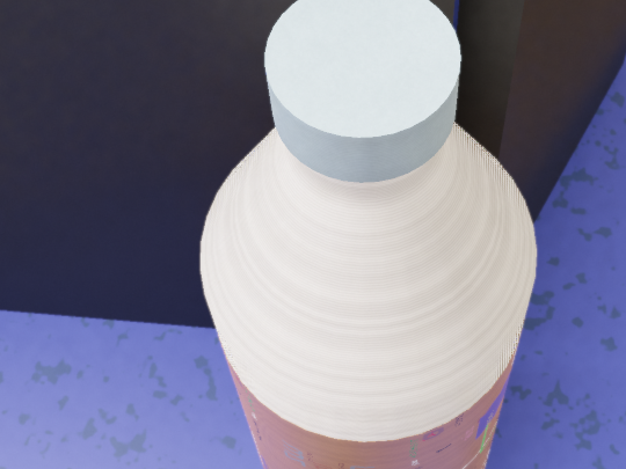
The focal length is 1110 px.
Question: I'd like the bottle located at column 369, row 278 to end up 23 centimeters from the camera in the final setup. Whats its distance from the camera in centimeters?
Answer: The camera is 19.1 centimeters from the bottle located at column 369, row 278.

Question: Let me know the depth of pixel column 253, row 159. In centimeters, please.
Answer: The depth is 20.9 centimeters.

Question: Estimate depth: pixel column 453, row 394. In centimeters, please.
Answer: 21.4 centimeters, roughly.

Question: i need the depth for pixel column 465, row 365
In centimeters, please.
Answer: It's 20.9 centimeters away.

